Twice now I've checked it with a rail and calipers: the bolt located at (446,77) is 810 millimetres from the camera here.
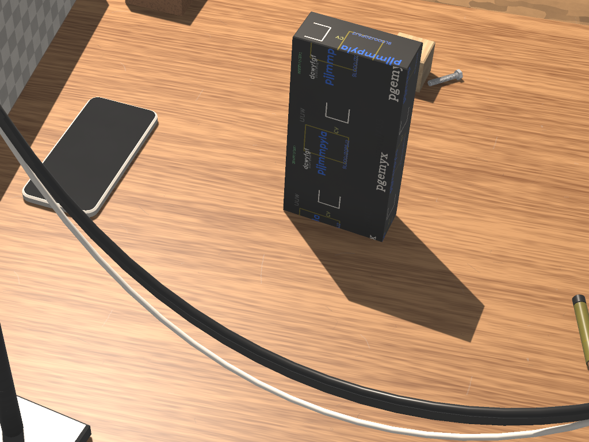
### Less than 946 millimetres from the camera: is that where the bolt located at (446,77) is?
Yep.

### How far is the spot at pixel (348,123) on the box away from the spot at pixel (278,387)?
156 millimetres.

